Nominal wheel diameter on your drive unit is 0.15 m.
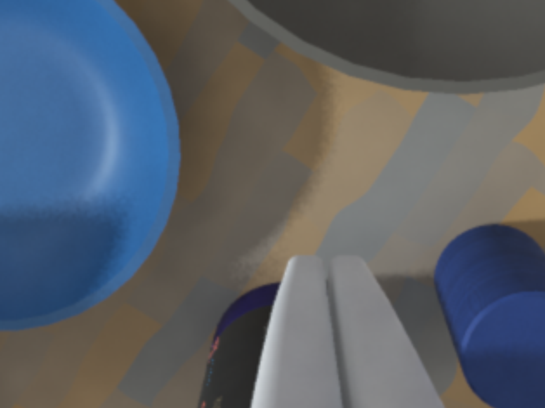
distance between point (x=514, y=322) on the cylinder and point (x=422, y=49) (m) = 0.067
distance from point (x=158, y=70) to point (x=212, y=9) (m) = 0.03
